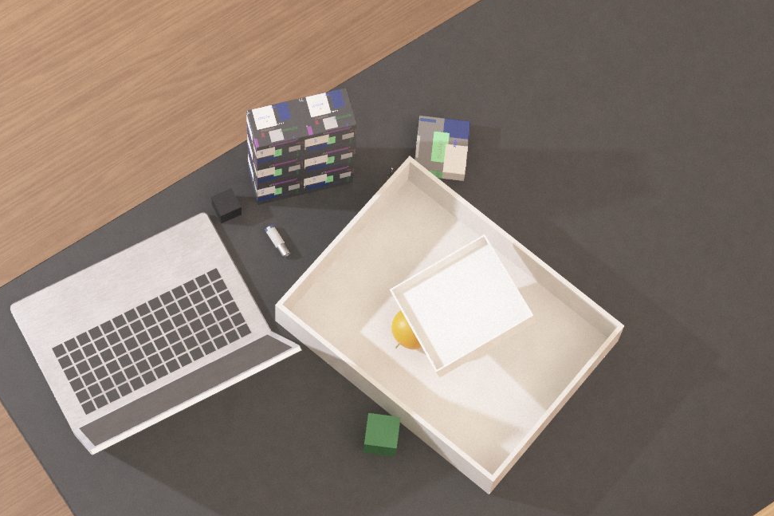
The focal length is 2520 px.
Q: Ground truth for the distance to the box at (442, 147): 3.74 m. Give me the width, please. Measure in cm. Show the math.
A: Distance ≈ 374.0 cm (given)
Opposite edges: (416, 145), (466, 151)
Span in pixels = sqrt((466 - 416)^2 + (151 - 145)^2) = 50 px
Real span = distance * span in pixels / focal length = 374.0 * 50 / 2520 = 7.4 cm
